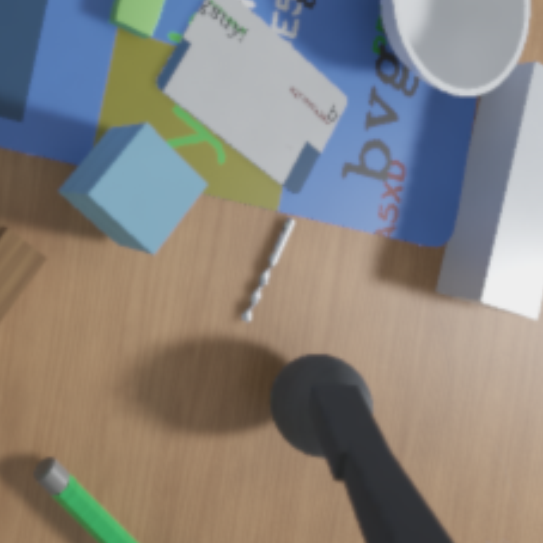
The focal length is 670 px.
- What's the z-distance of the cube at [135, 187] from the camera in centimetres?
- Somewhere near 22.7 cm.
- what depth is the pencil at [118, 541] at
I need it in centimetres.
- 27.2 cm.
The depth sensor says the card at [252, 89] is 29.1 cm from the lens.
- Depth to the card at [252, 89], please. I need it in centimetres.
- The camera is 29.1 cm from the card at [252, 89].
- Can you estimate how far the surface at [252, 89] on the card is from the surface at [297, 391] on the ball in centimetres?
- I get 12.9 cm.
